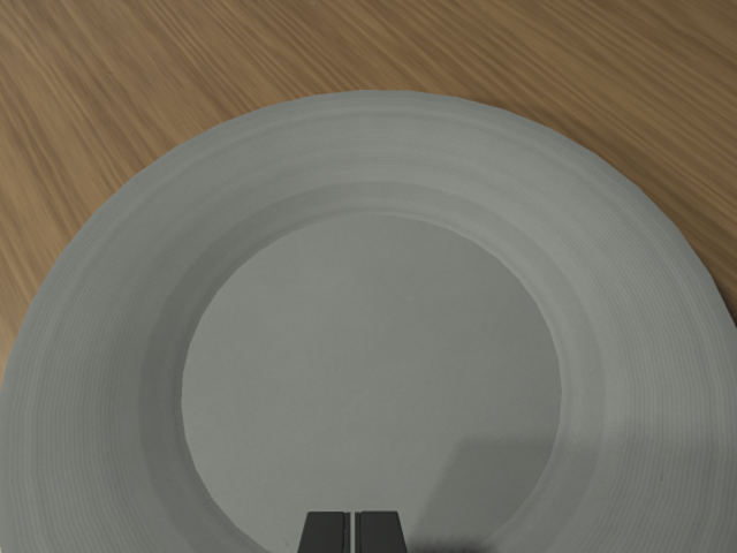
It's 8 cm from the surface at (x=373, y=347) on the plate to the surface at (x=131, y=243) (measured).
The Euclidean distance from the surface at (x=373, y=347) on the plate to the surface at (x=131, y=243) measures 8 cm.
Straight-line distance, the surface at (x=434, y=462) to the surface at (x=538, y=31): 19 cm.
